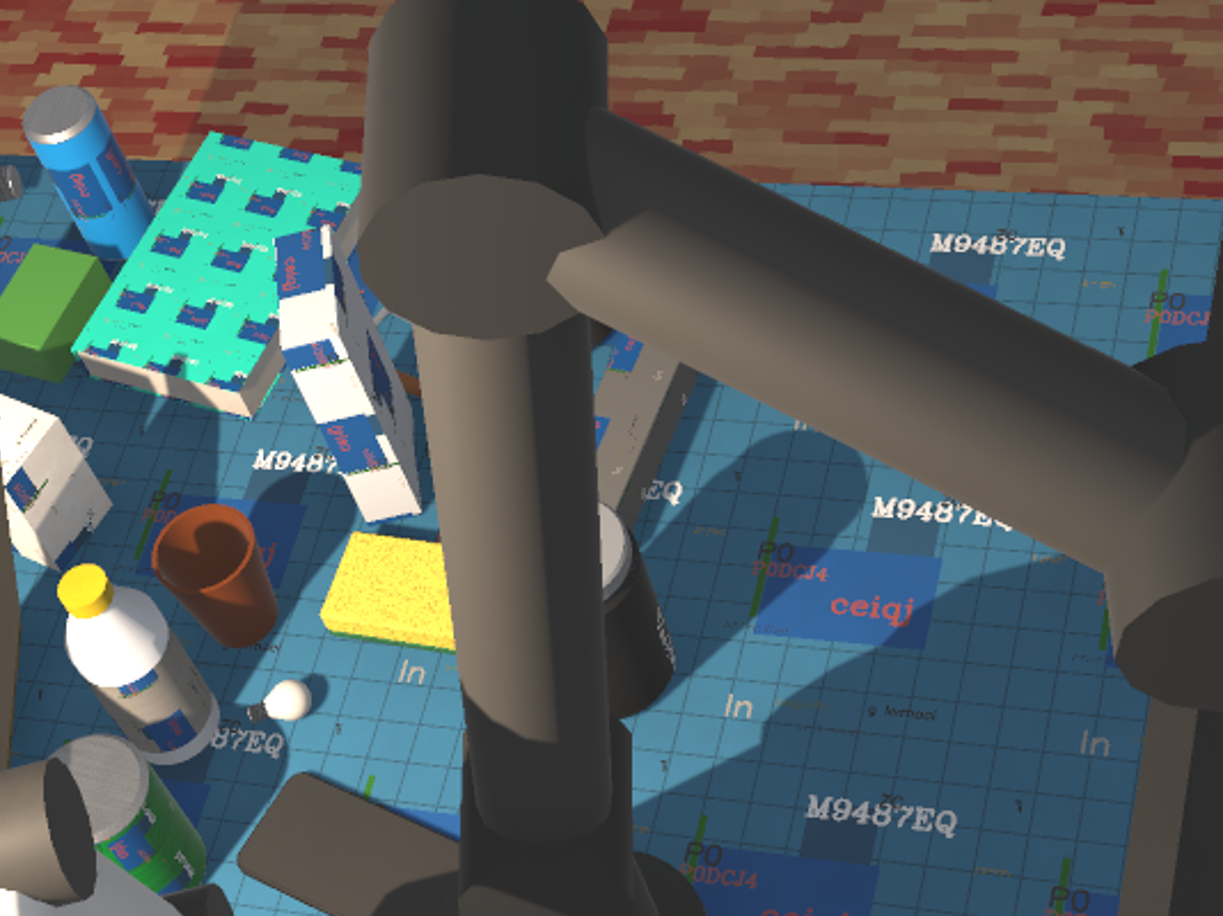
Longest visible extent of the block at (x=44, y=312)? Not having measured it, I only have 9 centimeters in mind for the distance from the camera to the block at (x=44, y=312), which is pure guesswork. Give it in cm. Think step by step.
Distance ≈ 191.2 cm
Opposite edges: (13, 372), (71, 252)
Apparent span = √((71 - 13)² + (372 - 252)²) = 133 px
Focal length ≈ 2740 px
Actual span = distance × apparent span / focal length = 191.2 × 133 / 2740 = 9.3 cm
